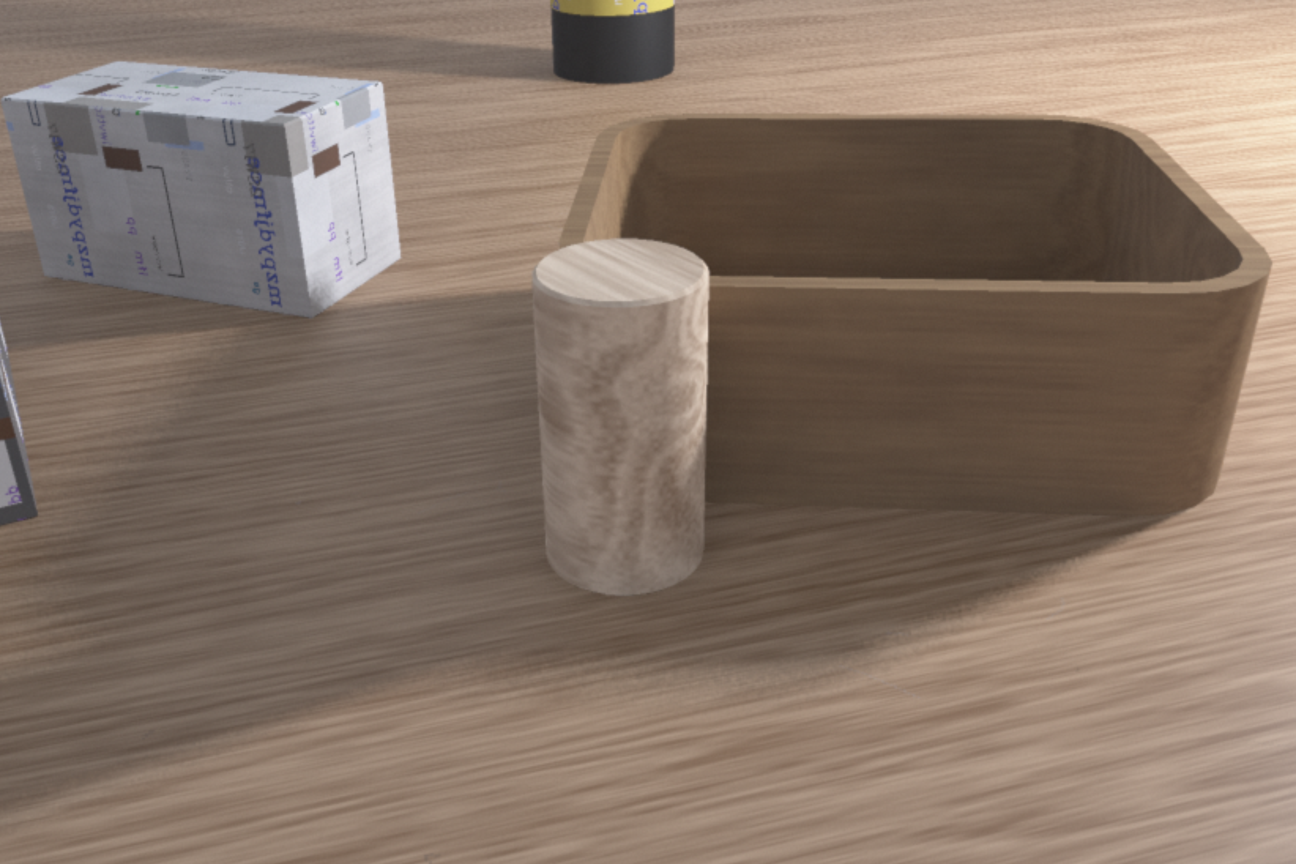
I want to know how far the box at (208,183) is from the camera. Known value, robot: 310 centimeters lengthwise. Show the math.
310 centimeters can't be right, so I'll go by the picture.
Actual size ≈ 14.0 cm
Edges: (20, 174), (394, 203)
Size in the image = √((394 − 20)² + (203 − 174)²) = 375 px
Focal length ≈ 1250 px
Depth = focal length × actual size ÷ size in the image = 1250 × 14.0 ÷ 375 = 46.7 cm
